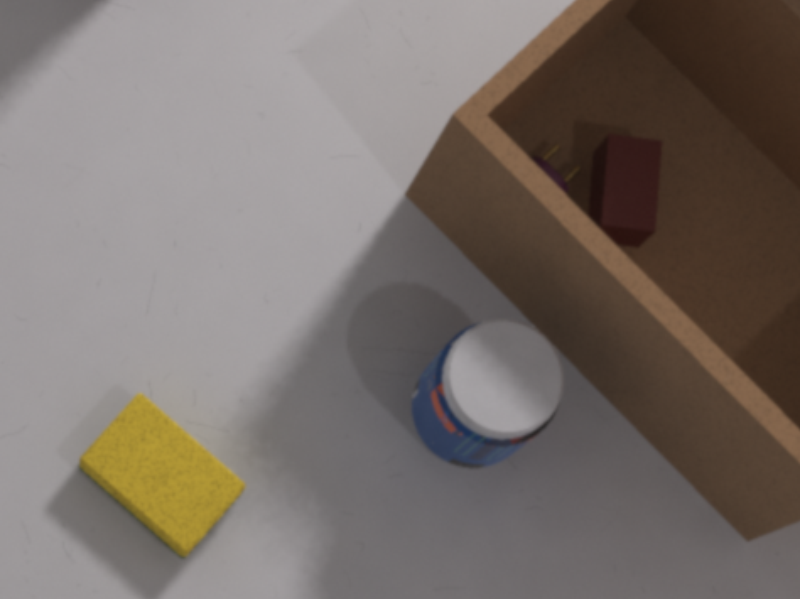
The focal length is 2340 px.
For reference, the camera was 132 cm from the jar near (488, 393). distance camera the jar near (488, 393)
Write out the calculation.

Distance ≈ 132.0 cm, as given
No estimate is needed, so the answer is 132.0 cm.
